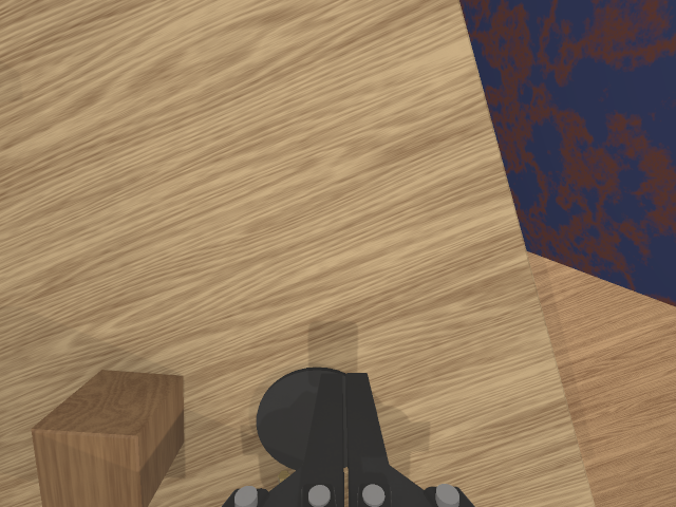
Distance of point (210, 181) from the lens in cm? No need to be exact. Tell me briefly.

Looks like 20 cm.

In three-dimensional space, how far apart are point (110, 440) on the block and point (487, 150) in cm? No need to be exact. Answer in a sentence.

My estimate is 28 cm.

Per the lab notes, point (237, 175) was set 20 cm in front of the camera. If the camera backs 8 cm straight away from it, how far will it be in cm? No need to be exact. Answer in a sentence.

That comes to 28 cm.

